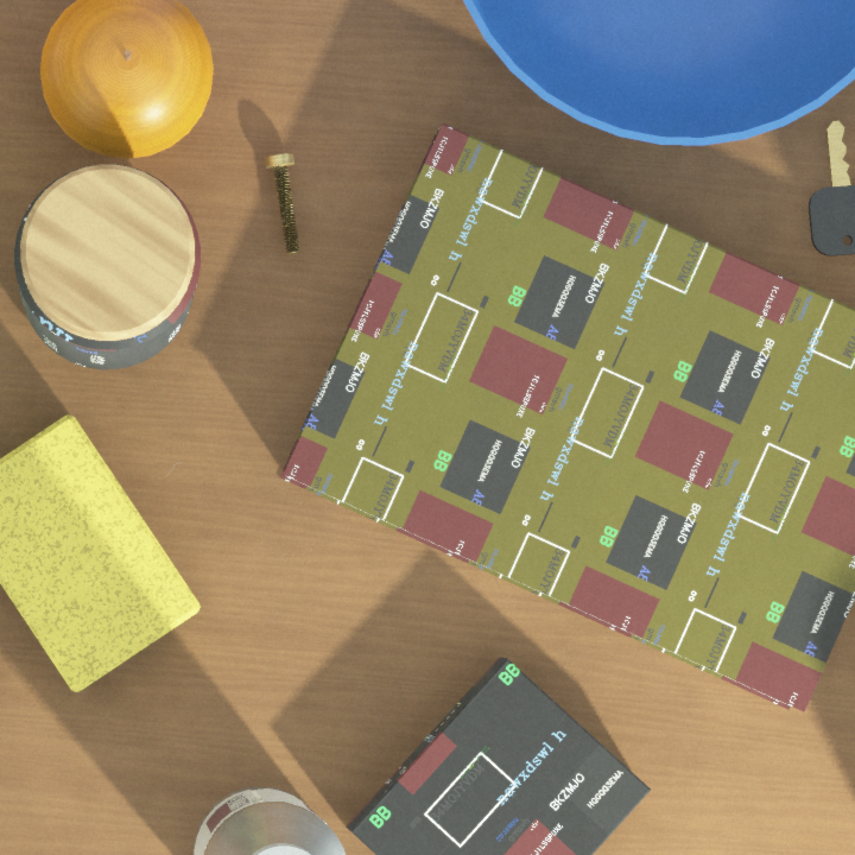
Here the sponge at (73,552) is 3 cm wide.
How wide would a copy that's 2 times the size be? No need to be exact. 6 cm
